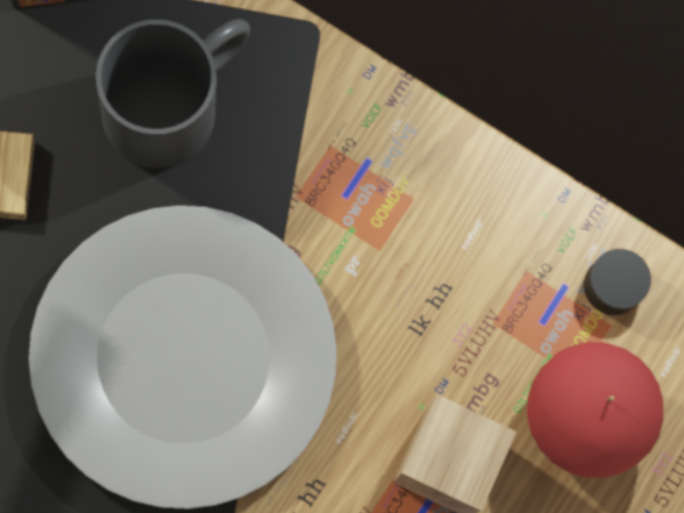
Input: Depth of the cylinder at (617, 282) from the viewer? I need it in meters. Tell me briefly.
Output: 1.207 meters.
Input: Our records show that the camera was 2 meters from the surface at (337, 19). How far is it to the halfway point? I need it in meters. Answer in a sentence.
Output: That would be 1 meter.
